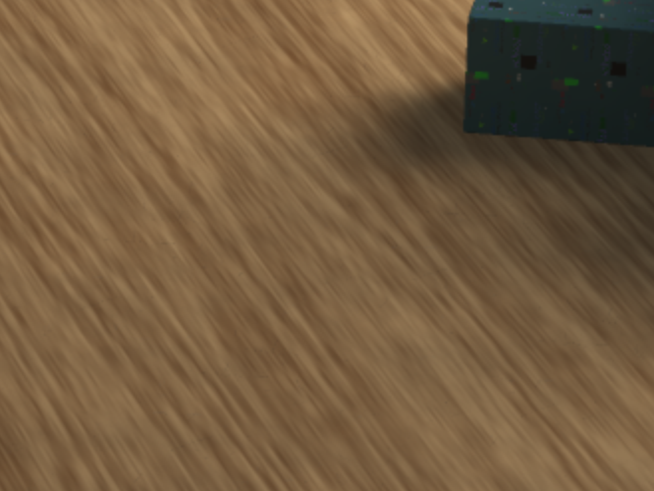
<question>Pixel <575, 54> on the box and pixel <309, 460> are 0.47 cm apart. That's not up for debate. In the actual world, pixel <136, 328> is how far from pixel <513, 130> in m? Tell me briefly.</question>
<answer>Straight line: 0.36 metres.</answer>
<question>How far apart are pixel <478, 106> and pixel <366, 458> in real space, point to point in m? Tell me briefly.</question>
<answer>About 0.46 metres apart.</answer>
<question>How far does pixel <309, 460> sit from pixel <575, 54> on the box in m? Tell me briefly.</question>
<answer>I think there's been a mix-up: it looks like 0.47 metres, not 0.47 cm.</answer>
